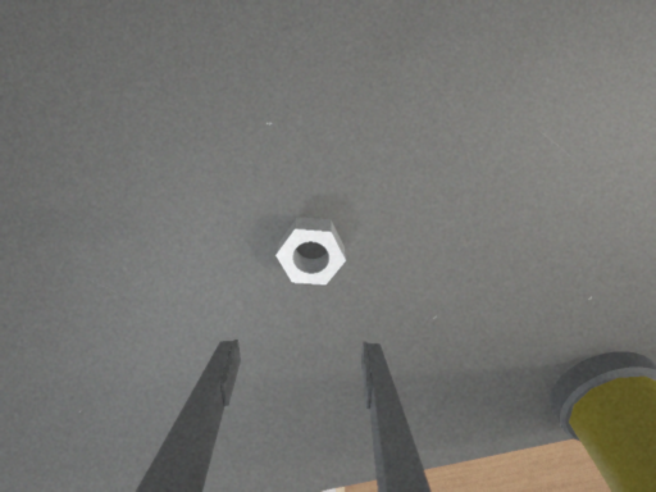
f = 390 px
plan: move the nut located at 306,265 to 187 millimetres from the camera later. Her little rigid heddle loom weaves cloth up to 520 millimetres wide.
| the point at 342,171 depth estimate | 244 millimetres |
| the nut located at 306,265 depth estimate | 263 millimetres |
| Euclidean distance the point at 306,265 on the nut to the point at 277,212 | 41 millimetres |
